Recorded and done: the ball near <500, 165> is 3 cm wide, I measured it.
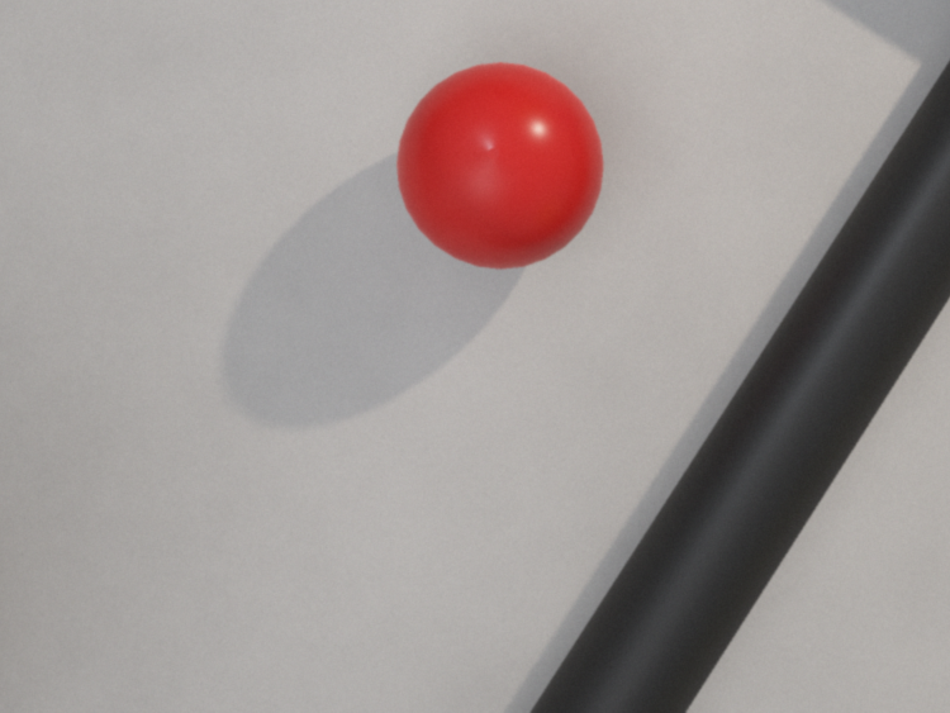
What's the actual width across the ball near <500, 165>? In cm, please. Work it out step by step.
Actual size = 3.0 cm (given)
Answer: 3.0 cm
